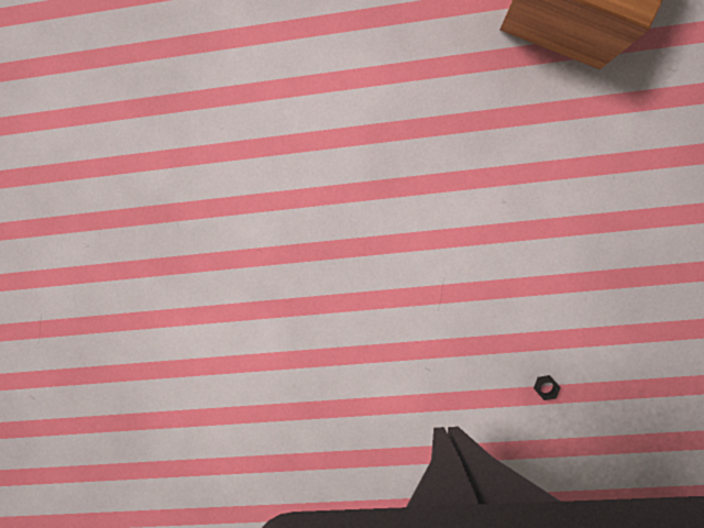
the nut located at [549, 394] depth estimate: 23 centimeters
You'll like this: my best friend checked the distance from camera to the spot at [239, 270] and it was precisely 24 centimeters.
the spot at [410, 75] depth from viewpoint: 22 centimeters
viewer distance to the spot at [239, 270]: 24 centimeters
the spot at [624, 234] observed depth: 22 centimeters
